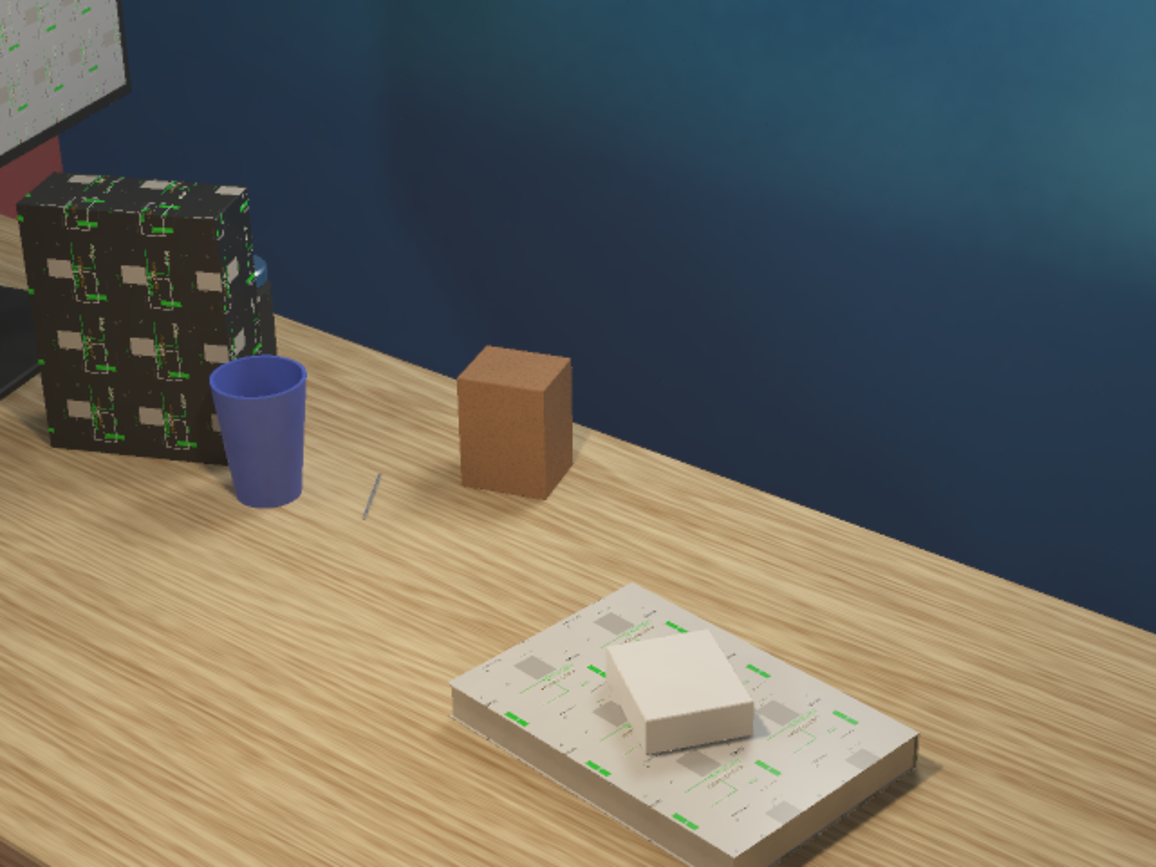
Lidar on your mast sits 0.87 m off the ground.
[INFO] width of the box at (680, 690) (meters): 0.08
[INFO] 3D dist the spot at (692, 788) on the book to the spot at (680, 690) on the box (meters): 0.07
